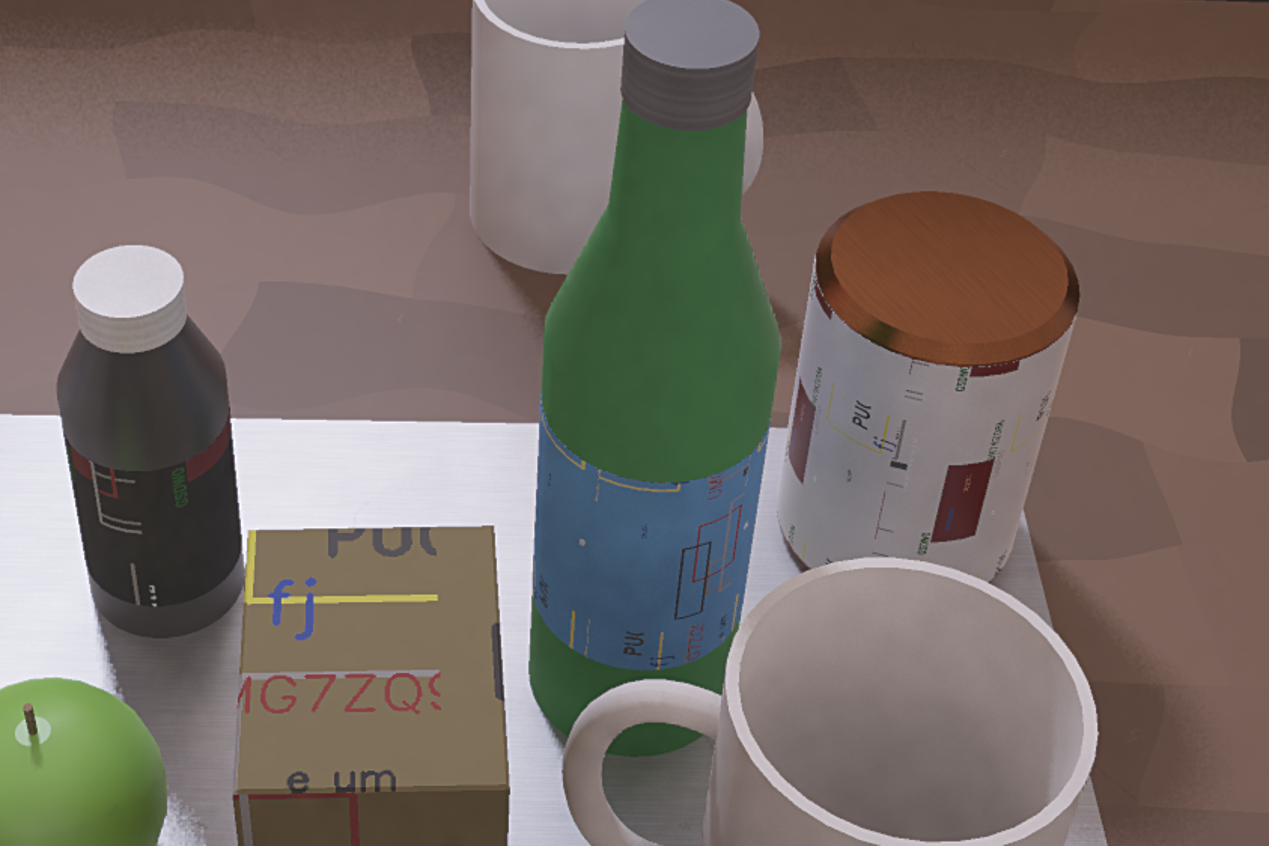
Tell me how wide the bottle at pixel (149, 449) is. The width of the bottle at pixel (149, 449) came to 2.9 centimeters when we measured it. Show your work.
True size = 2.9 cm (as stated)
No estimate is needed, so the answer is 2.9 cm.
